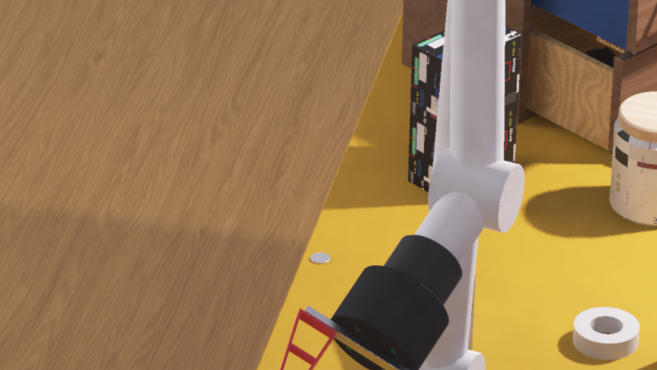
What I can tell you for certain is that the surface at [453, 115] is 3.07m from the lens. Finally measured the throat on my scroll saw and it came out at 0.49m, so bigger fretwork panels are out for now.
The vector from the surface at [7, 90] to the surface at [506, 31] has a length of 2.04m.
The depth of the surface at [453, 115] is 3.07m.
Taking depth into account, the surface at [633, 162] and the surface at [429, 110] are 0.21m apart.
